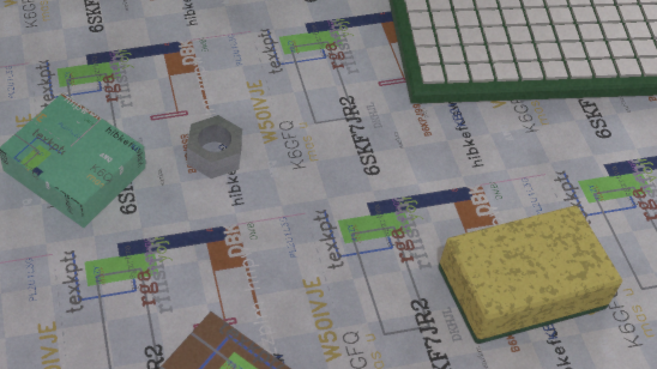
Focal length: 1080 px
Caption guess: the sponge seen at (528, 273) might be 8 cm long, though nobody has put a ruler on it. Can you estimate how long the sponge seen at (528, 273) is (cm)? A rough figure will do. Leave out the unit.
10
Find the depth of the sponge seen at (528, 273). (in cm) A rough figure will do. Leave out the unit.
70
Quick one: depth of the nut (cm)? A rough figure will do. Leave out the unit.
81
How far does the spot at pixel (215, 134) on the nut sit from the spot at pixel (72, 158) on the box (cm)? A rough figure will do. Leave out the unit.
11
